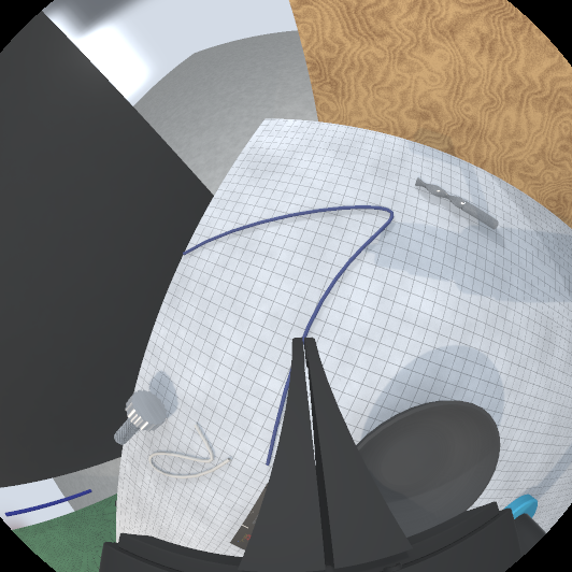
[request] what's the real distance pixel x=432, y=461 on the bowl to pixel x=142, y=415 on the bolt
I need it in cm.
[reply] 30.2 centimetres
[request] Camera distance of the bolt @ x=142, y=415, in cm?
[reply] 18.1 centimetres
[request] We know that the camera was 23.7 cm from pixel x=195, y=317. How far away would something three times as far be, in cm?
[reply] 71.1 centimetres
